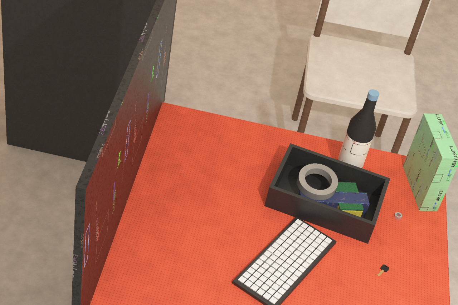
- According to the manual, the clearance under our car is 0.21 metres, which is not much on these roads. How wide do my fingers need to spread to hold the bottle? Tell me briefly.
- roughly 0.07 metres
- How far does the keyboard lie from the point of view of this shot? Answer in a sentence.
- It's 2.19 metres away.
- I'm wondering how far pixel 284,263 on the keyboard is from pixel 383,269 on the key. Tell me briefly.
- Estimated: 0.27 metres.
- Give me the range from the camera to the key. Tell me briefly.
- 2.24 metres from the camera.
